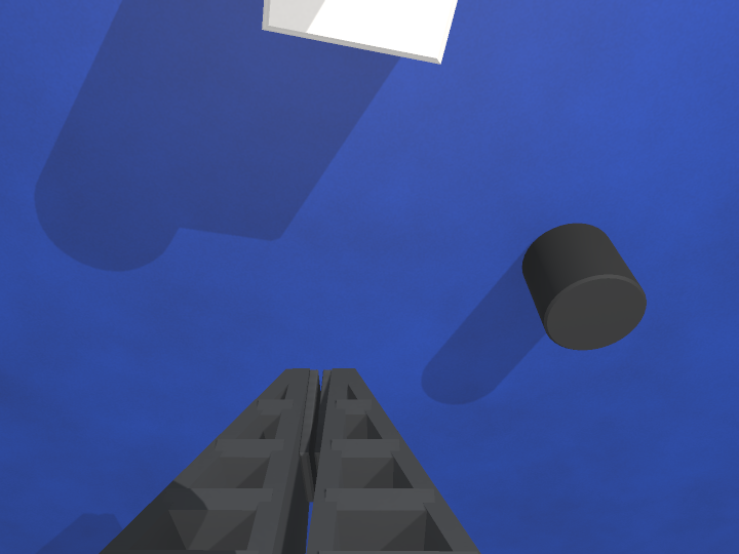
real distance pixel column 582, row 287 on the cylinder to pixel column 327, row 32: 3.6 inches
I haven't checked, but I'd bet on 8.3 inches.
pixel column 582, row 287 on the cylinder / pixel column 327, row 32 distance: 3.6 inches
